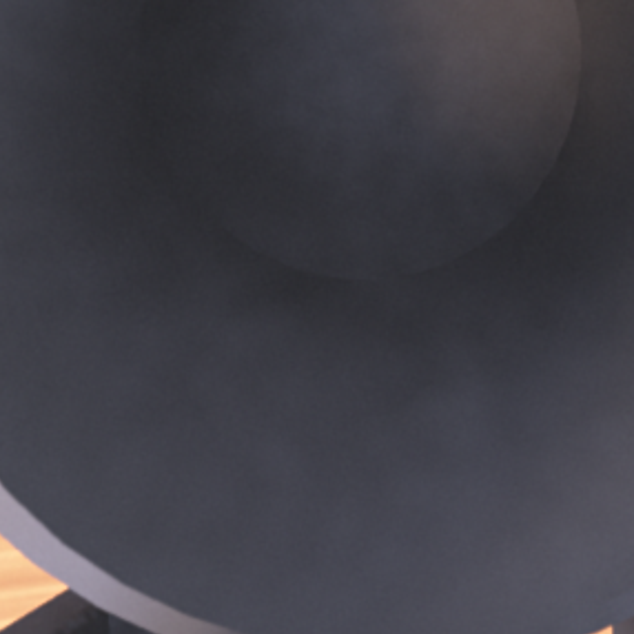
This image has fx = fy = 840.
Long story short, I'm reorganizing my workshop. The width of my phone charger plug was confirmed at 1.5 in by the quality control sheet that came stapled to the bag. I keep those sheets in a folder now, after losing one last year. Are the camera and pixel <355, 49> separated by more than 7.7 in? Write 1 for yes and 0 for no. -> 0
